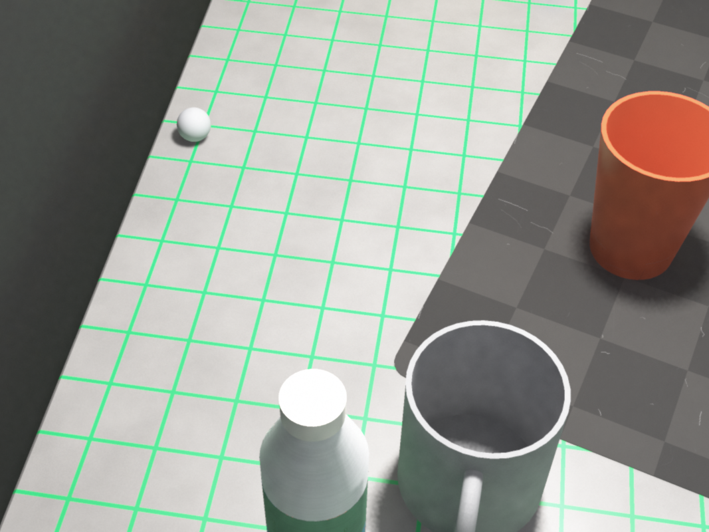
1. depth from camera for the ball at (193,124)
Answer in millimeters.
About 798 mm.
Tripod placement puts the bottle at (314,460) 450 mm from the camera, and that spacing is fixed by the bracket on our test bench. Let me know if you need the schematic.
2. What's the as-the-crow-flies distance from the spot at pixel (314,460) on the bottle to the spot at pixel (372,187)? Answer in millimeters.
About 321 mm.
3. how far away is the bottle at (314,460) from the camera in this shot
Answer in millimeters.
450 mm.
